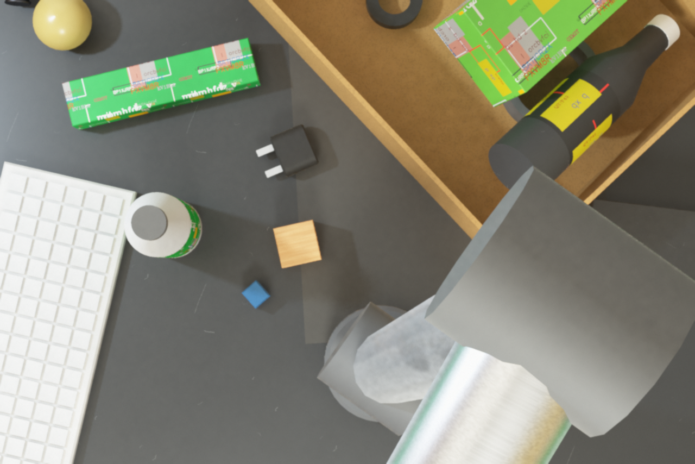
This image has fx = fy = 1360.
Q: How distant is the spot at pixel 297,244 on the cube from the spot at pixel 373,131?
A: ~0.13 m
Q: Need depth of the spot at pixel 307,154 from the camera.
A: ~1.31 m
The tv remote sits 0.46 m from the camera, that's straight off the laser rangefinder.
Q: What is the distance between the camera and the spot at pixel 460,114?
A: ~1.33 m
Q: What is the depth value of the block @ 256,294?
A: ~1.31 m
